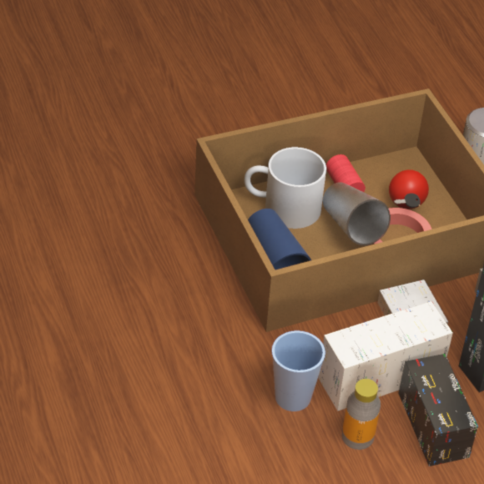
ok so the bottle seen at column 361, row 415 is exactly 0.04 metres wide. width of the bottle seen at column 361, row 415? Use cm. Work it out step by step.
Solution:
Real size ≈ 4.0 cm (given)
No estimate is needed, so the answer is 4.0 cm.
